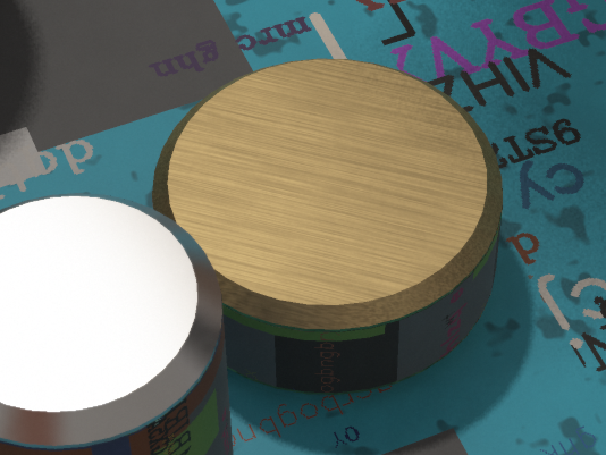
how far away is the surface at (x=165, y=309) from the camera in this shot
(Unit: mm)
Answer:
about 337 millimetres
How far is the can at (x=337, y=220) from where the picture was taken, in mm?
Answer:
about 475 millimetres
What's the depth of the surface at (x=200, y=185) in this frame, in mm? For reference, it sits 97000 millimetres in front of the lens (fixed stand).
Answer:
It looks closer to 482 millimetres, so I'd double-check that 97000 millimetres.
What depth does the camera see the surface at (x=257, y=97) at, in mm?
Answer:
about 499 millimetres
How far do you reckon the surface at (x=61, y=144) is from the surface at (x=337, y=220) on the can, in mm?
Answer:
about 98 millimetres
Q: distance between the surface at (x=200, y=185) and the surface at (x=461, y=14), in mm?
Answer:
about 119 millimetres
